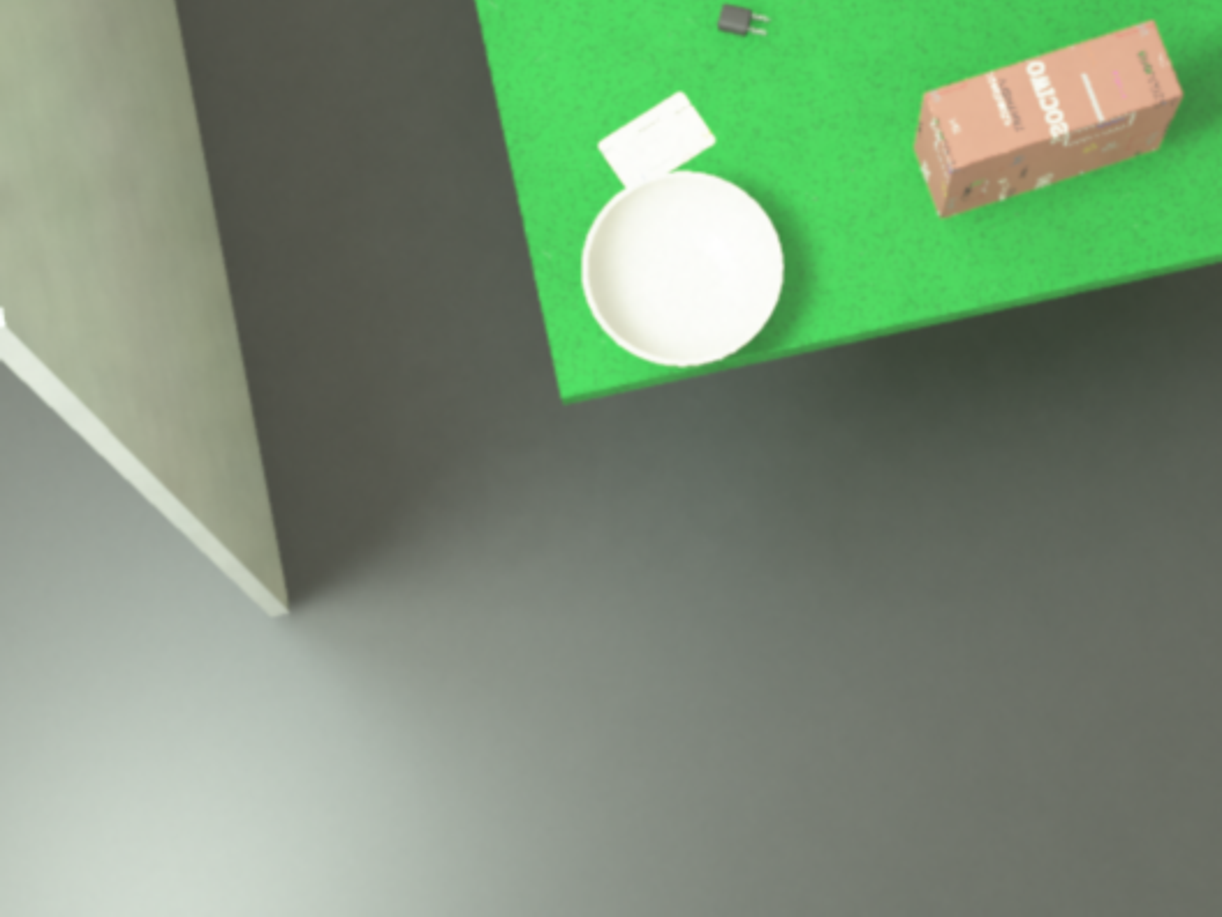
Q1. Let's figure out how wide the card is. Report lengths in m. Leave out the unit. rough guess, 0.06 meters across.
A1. 0.05

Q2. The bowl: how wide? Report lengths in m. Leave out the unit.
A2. 0.16

